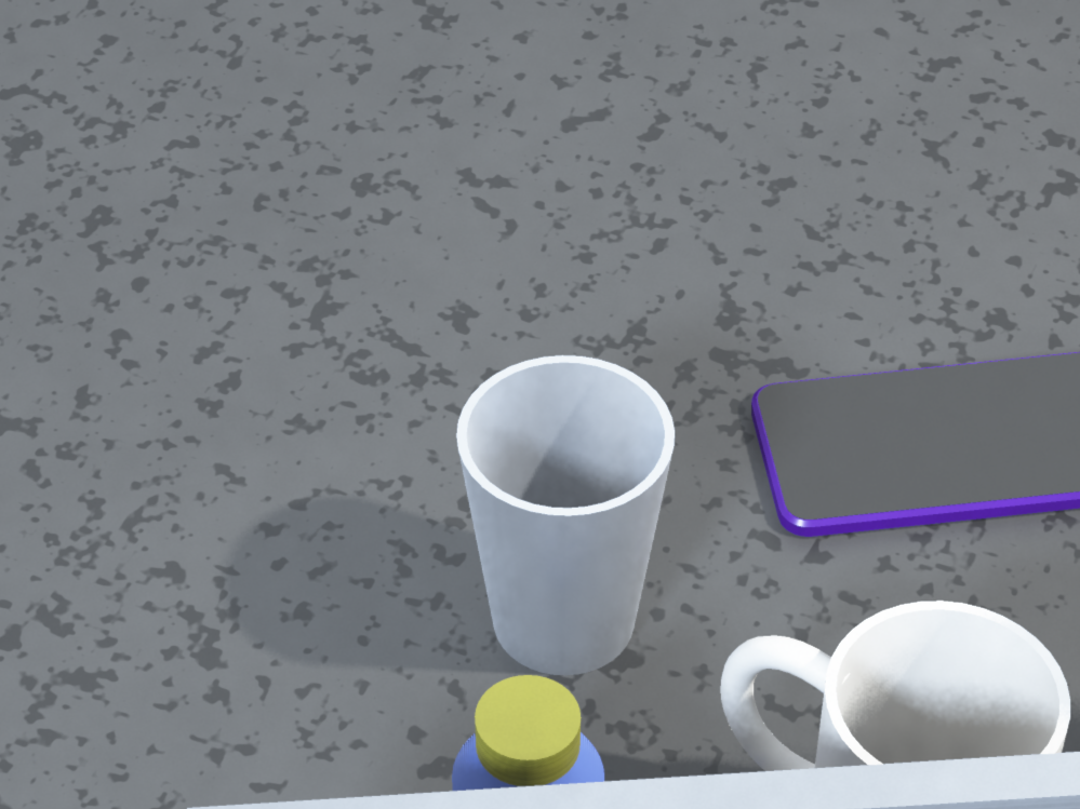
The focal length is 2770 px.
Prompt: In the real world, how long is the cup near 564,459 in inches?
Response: 4.1 in

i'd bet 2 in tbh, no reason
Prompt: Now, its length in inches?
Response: 4.1 in

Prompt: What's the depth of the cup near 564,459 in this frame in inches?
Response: 35.7 in

